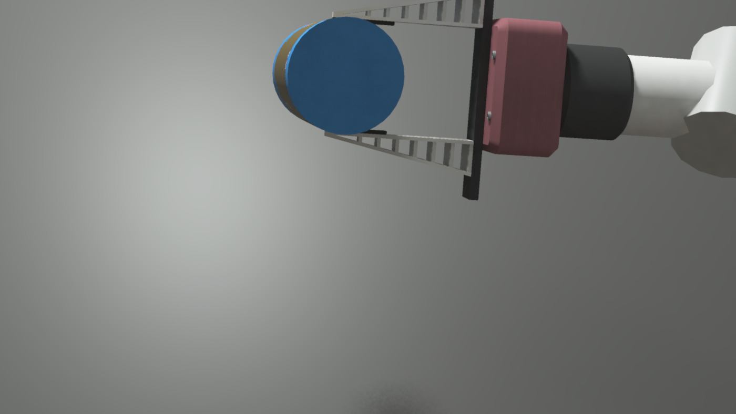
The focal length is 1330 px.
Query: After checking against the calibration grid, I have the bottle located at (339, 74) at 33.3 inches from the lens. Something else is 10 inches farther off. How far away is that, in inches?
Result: 43.3 inches
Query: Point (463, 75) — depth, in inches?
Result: 52.7 inches
